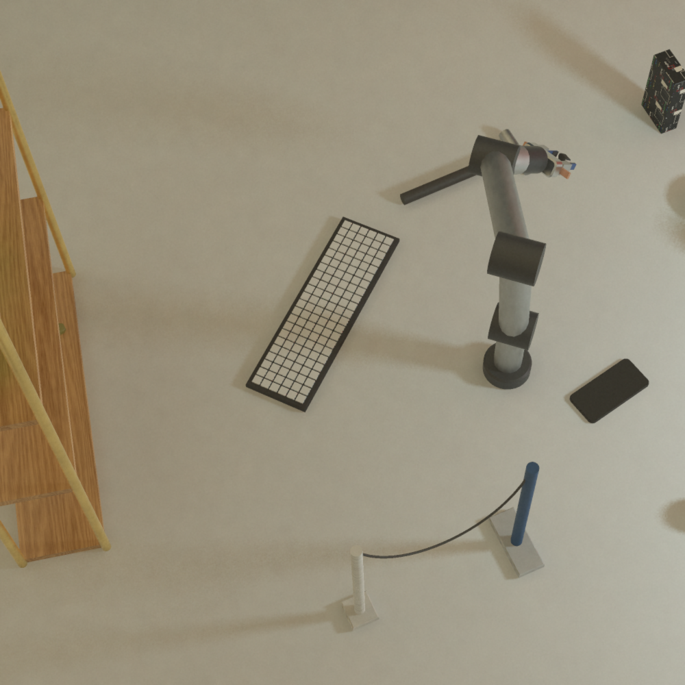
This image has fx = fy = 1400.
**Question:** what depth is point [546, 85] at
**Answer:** Point [546, 85] is at a depth of 3.09 m.

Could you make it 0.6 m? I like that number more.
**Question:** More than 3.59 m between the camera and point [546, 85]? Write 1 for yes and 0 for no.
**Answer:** 0

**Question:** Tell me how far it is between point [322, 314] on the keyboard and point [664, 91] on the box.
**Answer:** As the crow flies, point [322, 314] on the keyboard to point [664, 91] on the box is 0.86 m.

